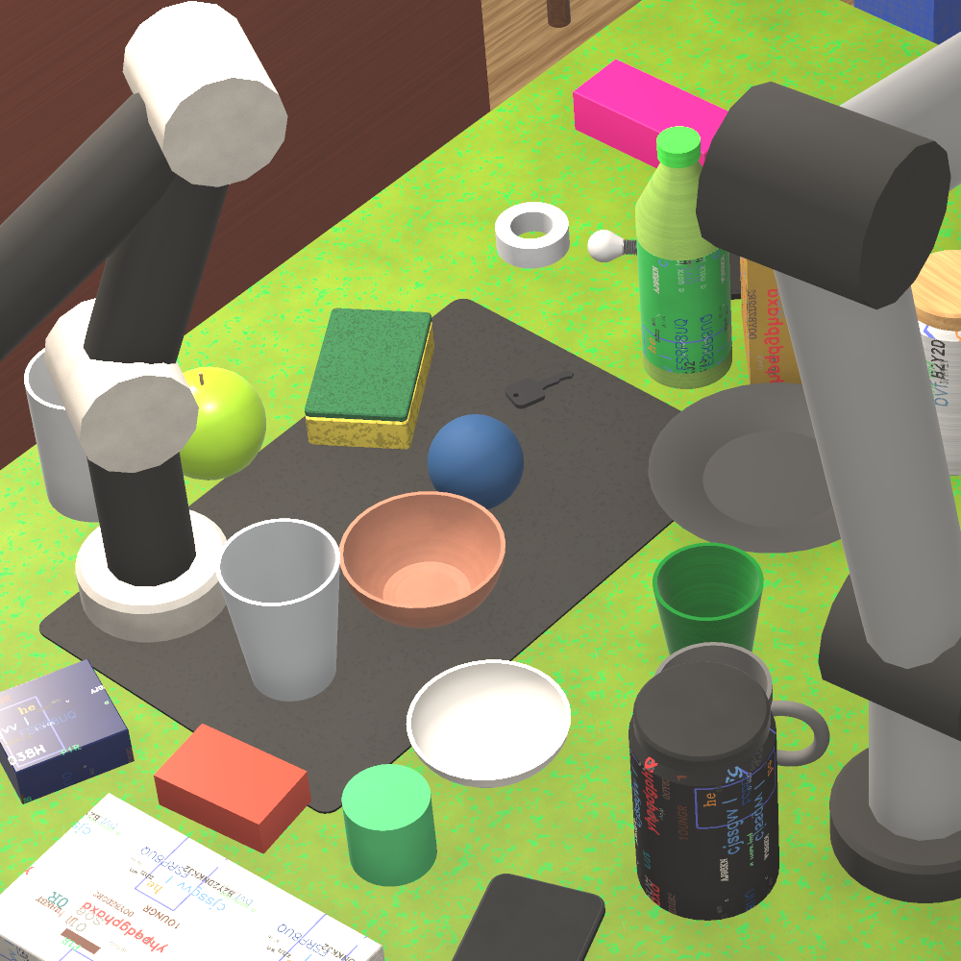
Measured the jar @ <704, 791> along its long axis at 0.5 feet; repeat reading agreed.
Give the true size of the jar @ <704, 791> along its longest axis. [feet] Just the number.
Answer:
0.5
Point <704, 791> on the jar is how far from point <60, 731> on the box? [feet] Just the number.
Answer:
1.4
